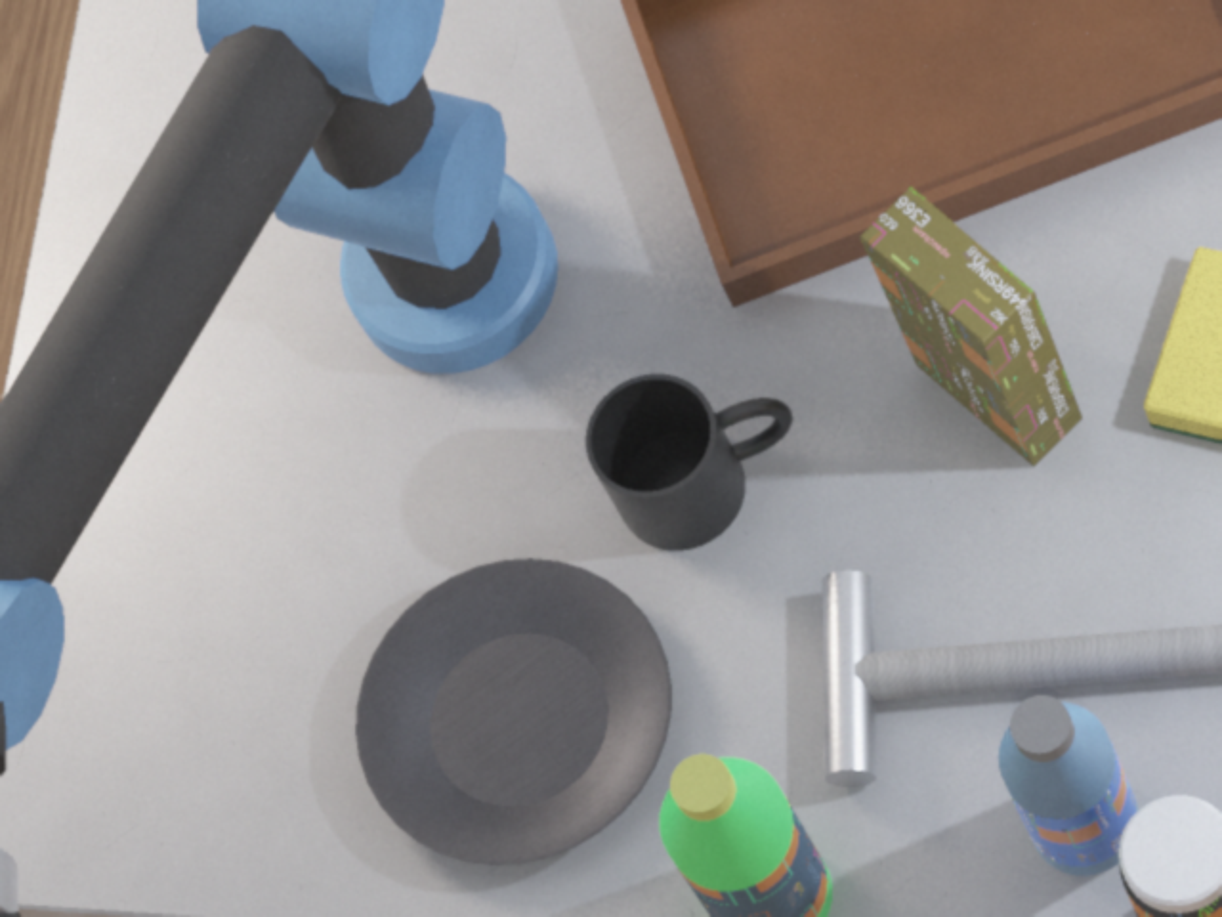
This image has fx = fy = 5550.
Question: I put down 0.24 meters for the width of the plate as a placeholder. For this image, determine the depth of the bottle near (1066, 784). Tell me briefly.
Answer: About 2.72 meters.

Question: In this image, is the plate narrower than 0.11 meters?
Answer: nope

